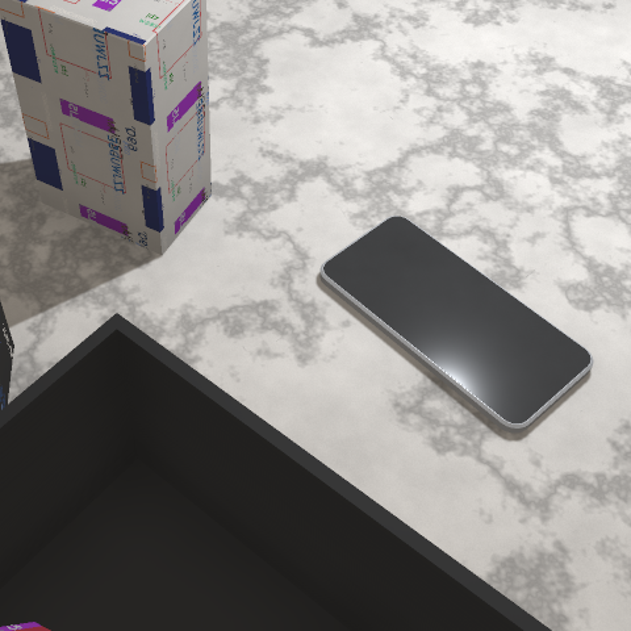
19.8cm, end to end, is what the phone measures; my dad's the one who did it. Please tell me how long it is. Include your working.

Real size = 19.8 cm (from the question)
So the length is 19.8 cm.
